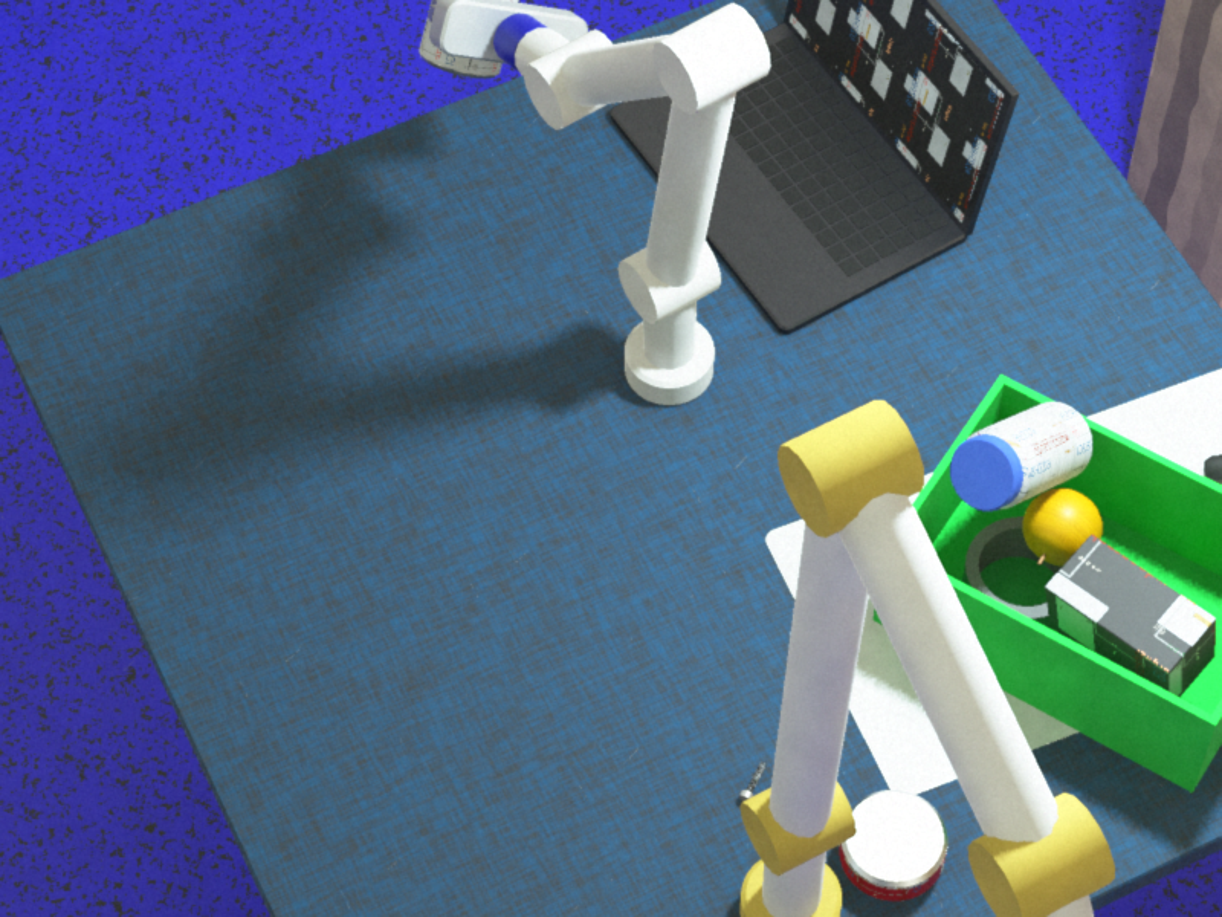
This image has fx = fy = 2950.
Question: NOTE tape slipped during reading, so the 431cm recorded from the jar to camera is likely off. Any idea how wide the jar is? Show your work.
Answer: Depth ≈ 236.8 cm
Edges: (1003, 421), (1037, 492)
Size in the image = √((1037 − 1003)² + (492 − 421)²) = 79 px
True size = depth × size in the image ÷ focal length = 236.8 × 79 ÷ 2950 = 6.3 cm
